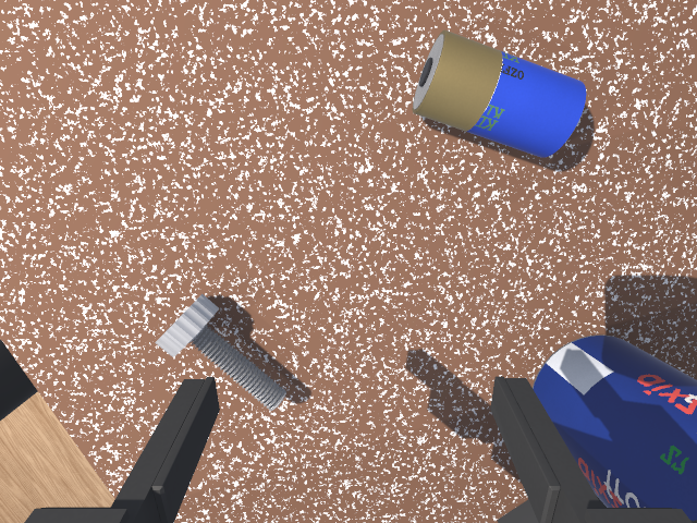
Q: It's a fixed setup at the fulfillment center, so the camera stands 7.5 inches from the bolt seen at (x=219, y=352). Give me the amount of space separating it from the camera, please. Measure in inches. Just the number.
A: 7.5
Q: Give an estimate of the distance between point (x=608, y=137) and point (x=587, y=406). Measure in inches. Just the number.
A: 4.9
